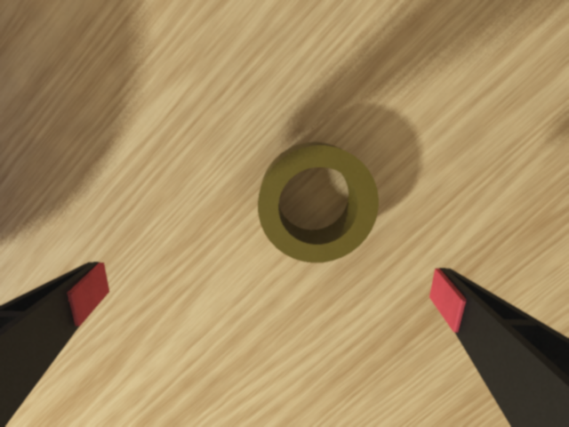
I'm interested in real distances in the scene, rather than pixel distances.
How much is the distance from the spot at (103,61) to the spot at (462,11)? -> Roughly 14.4 cm
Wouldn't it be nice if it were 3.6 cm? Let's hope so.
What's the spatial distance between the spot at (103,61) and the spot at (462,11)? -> Roughly 14.4 cm
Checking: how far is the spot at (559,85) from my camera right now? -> Roughly 14.1 cm
